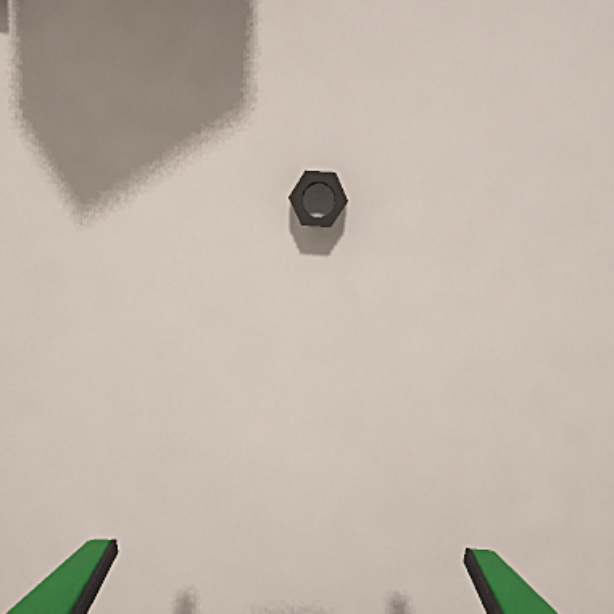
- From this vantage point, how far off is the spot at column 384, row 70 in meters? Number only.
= 0.141
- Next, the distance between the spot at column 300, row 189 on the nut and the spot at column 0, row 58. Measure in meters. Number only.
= 0.103
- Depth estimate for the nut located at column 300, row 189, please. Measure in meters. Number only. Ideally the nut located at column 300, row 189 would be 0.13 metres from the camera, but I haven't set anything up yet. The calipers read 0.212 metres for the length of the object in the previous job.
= 0.139
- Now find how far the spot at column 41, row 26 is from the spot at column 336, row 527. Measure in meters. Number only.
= 0.2
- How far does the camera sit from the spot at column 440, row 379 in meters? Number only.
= 0.157
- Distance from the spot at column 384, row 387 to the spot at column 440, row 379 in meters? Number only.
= 0.02
